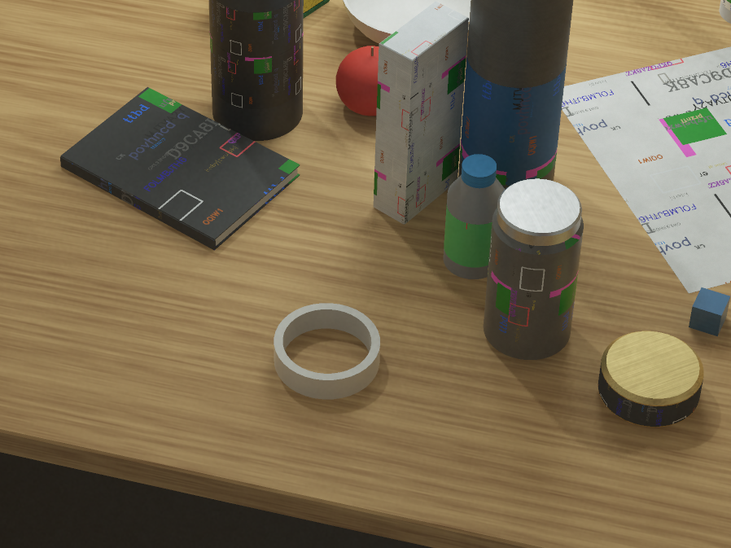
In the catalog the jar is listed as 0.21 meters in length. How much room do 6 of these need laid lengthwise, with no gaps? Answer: Going by the figure you gave, it's 1.26 meters.
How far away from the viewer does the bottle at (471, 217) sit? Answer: The bottle at (471, 217) is at a depth of 2.53 meters.
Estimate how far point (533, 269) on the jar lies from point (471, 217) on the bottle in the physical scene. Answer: Going straight from point (471, 217) on the bottle to point (533, 269) on the jar covers 0.16 meters.
